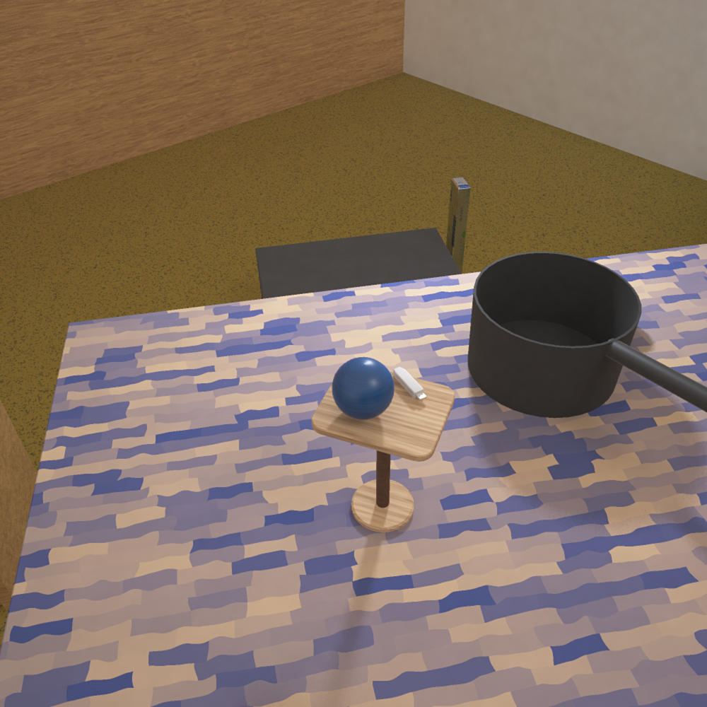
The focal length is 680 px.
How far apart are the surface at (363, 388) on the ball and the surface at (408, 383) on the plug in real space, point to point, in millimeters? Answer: 76
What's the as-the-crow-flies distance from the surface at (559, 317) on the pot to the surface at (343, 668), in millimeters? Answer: 572
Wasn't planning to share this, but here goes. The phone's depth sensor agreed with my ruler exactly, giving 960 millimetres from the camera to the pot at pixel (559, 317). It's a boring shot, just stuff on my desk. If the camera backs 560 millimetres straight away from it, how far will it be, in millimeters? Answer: 1520
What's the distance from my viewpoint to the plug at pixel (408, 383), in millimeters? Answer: 648
